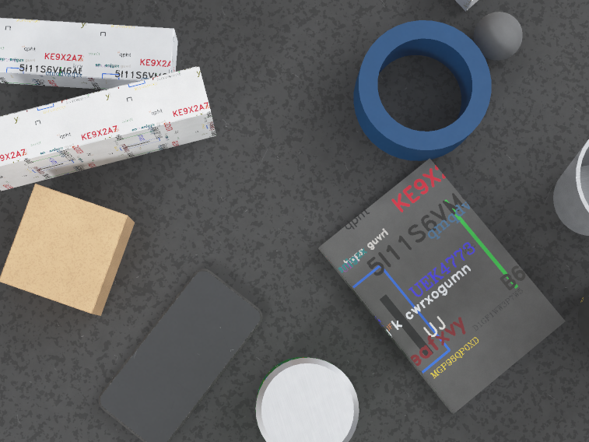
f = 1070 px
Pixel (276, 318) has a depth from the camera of 88 cm.
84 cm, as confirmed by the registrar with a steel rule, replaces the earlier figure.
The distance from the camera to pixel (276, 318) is 84 cm.
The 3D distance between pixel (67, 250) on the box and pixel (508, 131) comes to 36 cm.
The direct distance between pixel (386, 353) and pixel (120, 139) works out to 26 cm.
